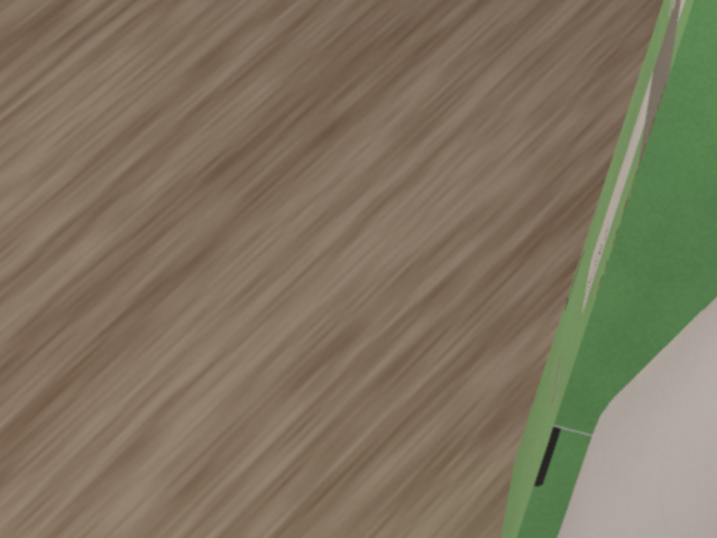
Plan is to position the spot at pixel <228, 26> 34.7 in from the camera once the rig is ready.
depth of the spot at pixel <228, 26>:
35.7 in.
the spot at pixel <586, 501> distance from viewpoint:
24.4 in.
